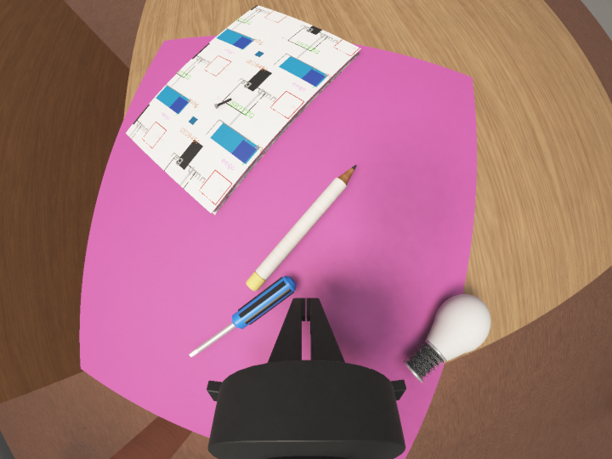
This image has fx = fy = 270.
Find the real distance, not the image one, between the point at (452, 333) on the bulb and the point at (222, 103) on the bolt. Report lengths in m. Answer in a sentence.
In the real scene, the point at (452, 333) on the bulb and the point at (222, 103) on the bolt are separated by 0.28 m, point to point.
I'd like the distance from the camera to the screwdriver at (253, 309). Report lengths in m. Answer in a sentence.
The camera is separated from the screwdriver at (253, 309) by 0.2 m.
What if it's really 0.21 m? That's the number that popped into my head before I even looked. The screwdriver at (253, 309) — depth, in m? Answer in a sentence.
Along the camera's viewing axis, the screwdriver at (253, 309) is 0.2 m out.
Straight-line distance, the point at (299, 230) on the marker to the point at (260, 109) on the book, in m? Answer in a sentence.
The distance from the point at (299, 230) on the marker to the point at (260, 109) on the book is 0.12 m.
